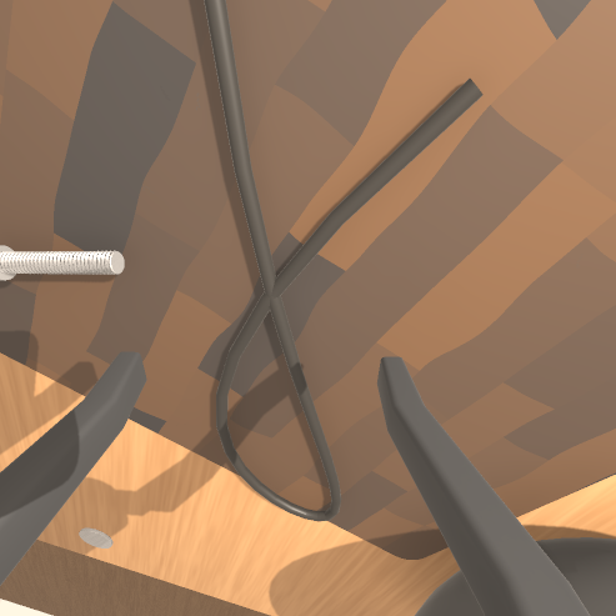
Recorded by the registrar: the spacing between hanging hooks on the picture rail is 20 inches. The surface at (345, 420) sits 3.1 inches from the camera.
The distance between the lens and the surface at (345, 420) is 3.1 inches.
